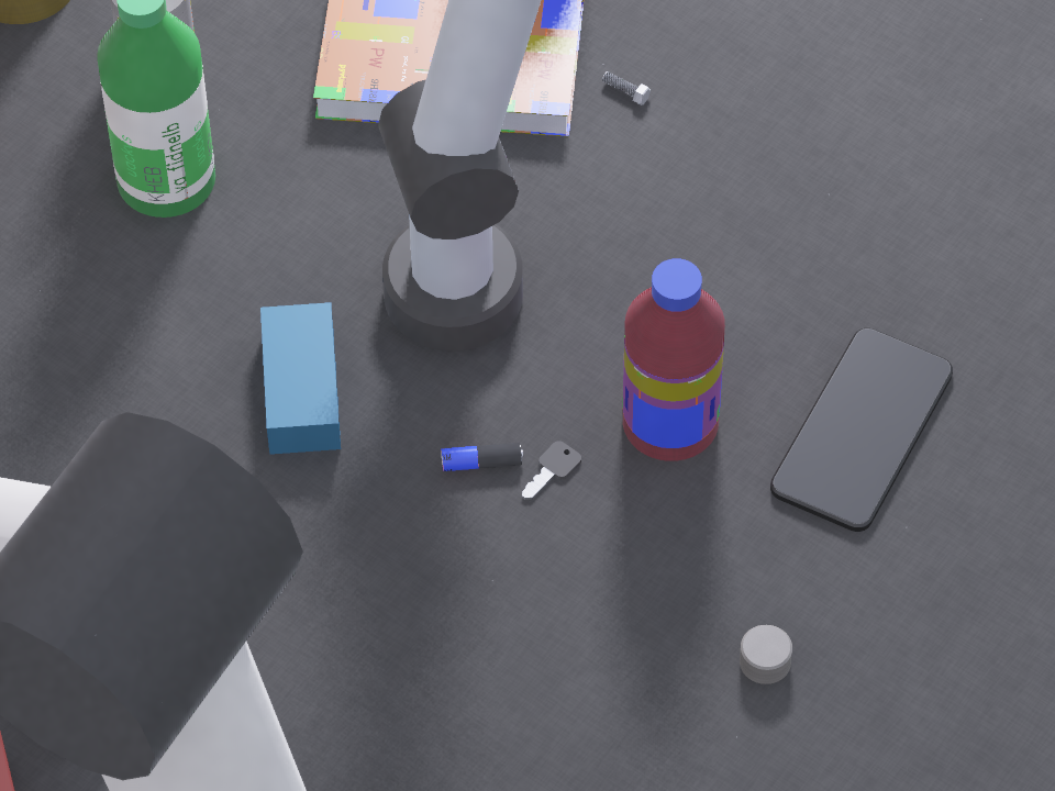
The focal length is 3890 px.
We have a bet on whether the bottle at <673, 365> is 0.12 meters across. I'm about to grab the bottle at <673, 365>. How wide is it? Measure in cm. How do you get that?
Depth ≈ 238.5 cm
Edges: (624, 358), (722, 361)
Apparent size = sqrt((722 - 624)^2 + (361 - 358)^2) = 98 px
True size = depth * apparent size / focal length = 238.5 * 98 / 3890 = 6.0 cm
